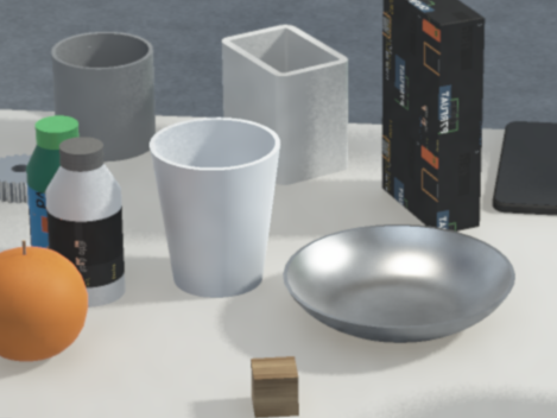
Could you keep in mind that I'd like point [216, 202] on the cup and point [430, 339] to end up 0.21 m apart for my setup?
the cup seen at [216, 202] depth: 1.82 m
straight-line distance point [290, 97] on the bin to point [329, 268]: 0.19 m
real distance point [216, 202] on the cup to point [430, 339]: 0.18 m
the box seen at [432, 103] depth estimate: 1.91 m
